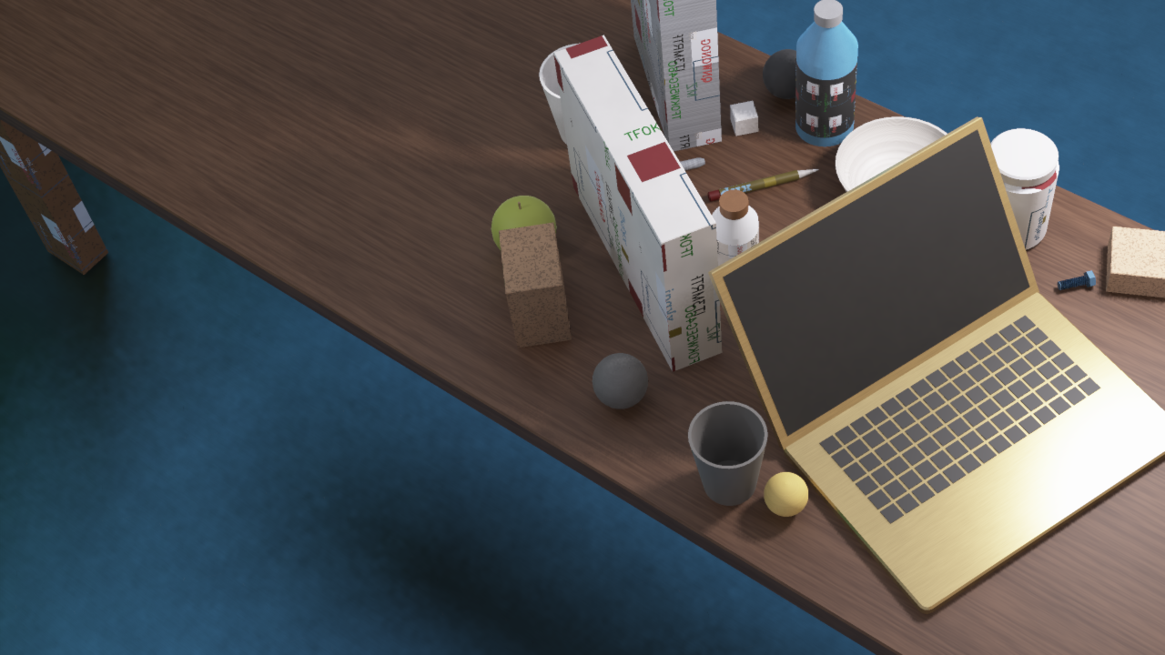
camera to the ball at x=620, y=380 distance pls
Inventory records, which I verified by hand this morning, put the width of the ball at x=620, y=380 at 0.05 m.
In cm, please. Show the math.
Real size = 5.0 cm (from the question)
Edges: (592, 381), (647, 381)
Size in pixels = 647 - 592 = 55 px
Focal length ≈ 1690 px
Depth = focal length * real size / size in pixels = 1690 * 5.0 / 55 = 153.6 cm
